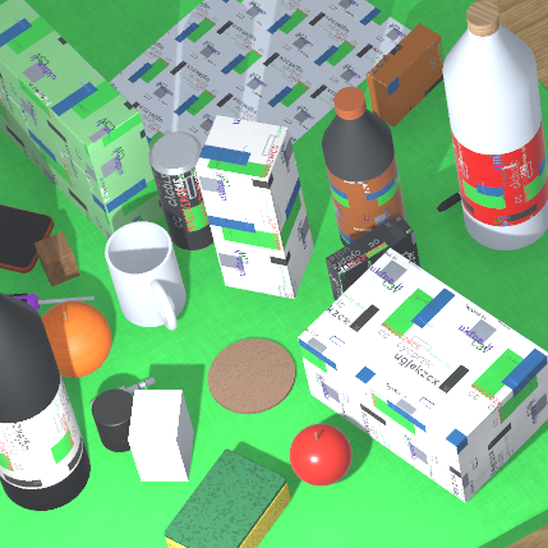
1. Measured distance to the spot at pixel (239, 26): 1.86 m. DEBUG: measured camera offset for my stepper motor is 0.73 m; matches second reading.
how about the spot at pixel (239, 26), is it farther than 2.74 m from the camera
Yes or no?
no
